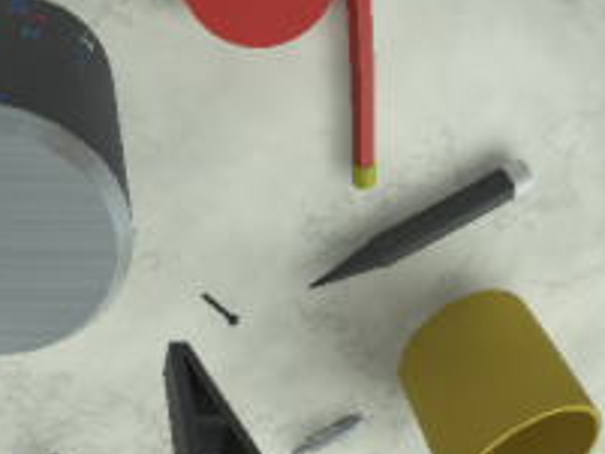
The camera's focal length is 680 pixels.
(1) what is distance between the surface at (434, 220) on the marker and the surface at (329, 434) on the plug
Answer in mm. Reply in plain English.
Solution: roughly 147 mm
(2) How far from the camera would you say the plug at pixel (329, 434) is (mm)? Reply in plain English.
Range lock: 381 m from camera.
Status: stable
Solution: 381 m can't be right. It looks like about 381 mm.
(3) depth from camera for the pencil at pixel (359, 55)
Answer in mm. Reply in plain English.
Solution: Close to 254 mm.
